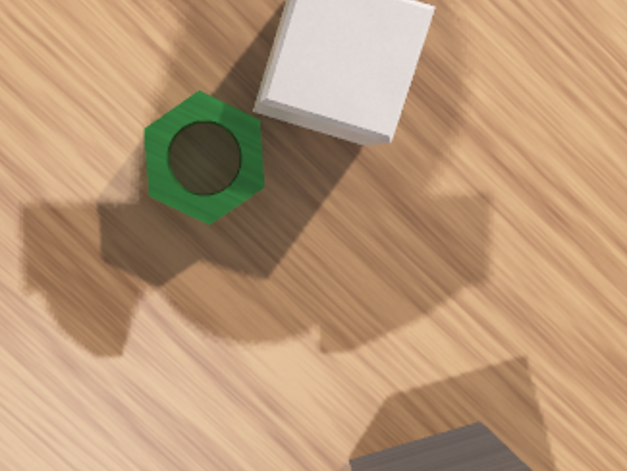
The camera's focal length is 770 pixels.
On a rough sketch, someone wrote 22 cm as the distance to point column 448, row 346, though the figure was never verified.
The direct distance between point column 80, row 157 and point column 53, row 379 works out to 7 cm.
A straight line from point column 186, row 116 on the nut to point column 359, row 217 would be 6 cm long.
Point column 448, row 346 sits 24 cm from the camera.
